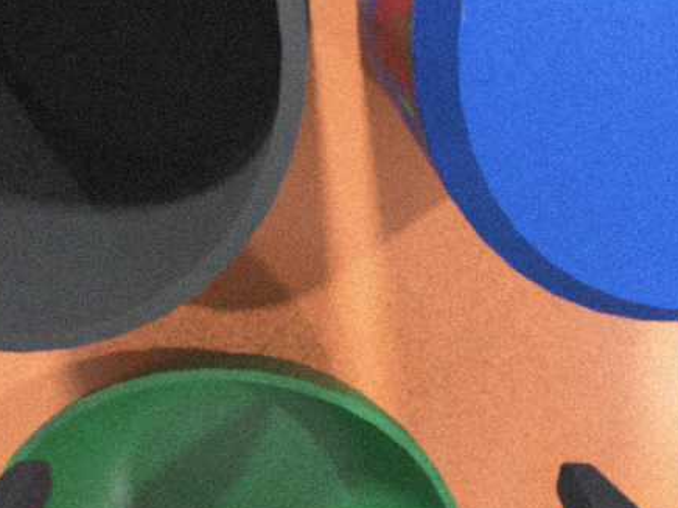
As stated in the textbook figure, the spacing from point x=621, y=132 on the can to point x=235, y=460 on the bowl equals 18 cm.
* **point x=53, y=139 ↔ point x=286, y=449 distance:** 12 cm.
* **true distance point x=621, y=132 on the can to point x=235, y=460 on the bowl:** 18 cm.
